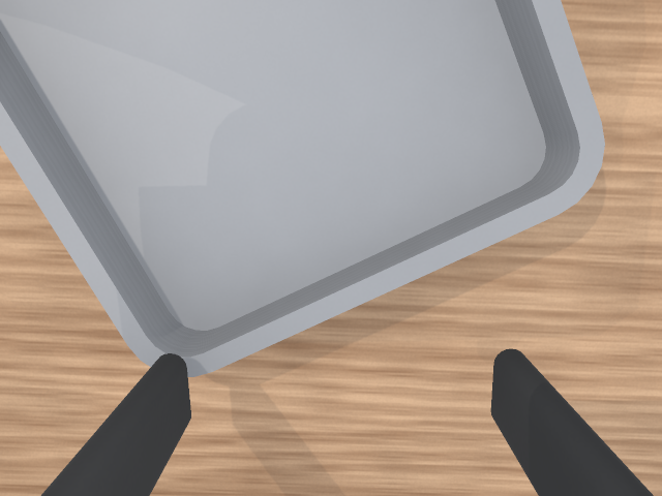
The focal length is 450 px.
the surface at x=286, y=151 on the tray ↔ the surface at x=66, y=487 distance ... 9 centimeters
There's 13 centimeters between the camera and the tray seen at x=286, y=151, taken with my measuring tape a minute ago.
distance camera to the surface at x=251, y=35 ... 12 centimeters
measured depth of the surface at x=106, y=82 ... 13 centimeters
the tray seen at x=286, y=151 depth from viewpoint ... 13 centimeters
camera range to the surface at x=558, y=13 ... 11 centimeters
